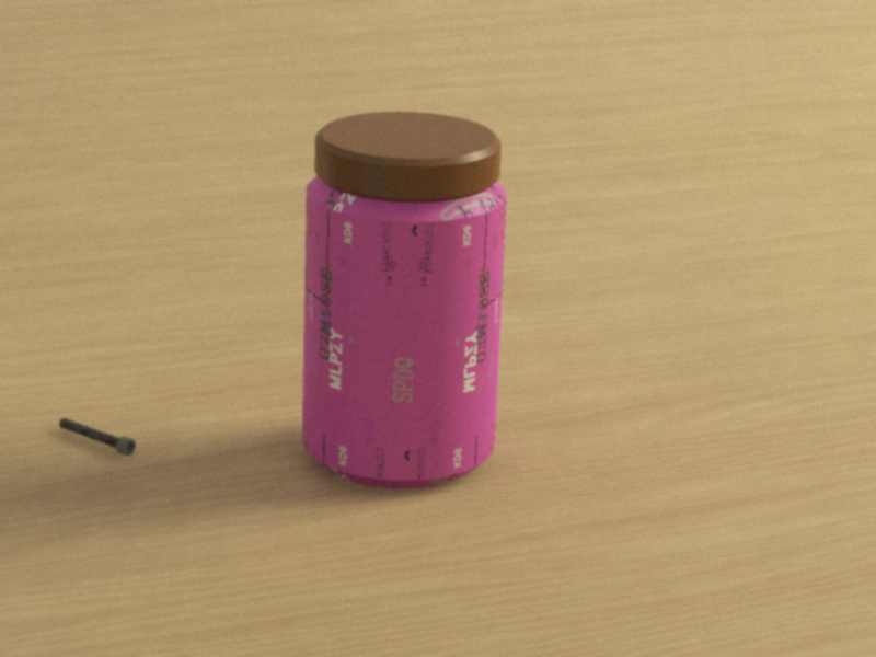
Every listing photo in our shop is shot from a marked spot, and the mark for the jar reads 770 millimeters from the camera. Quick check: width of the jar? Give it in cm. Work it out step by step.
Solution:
Depth ≈ 77.0 cm (as stated)
Endpoints: (305, 298), (501, 302)
Size in pixels = √((501 − 305)² + (302 − 298)²) = 196 px
Focal length ≈ 2260 px
Physical size = depth × size in pixels / focal length = 77.0 × 196 / 2260 = 6.7 cm
